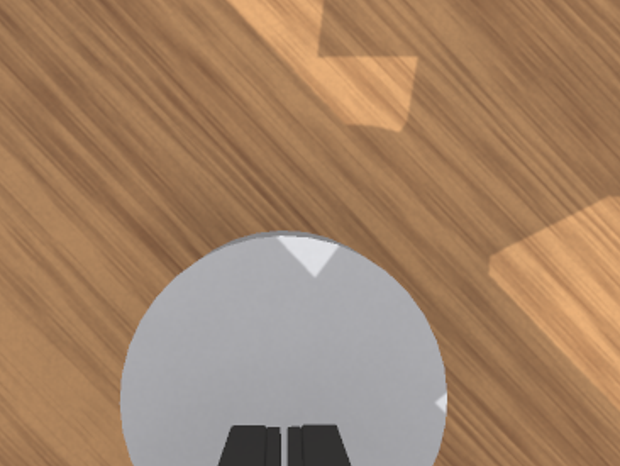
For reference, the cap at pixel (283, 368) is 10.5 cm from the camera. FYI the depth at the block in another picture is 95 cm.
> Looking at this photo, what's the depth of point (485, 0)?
approx. 12.5 cm
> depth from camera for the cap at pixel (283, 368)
10.5 cm
